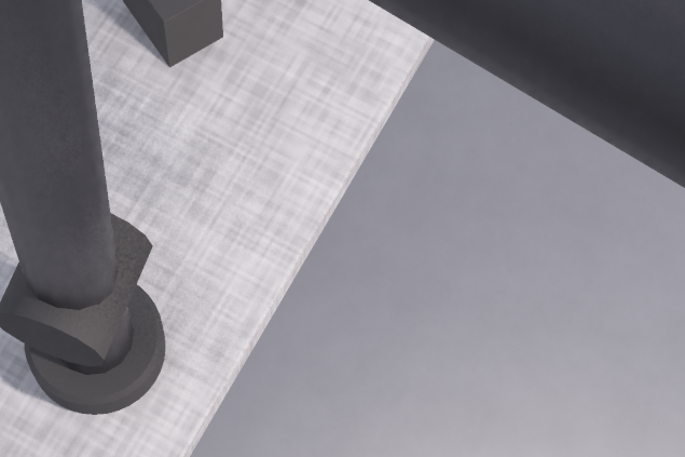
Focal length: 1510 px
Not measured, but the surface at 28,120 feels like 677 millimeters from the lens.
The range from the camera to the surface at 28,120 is 663 millimeters.
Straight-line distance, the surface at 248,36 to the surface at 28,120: 555 millimeters.
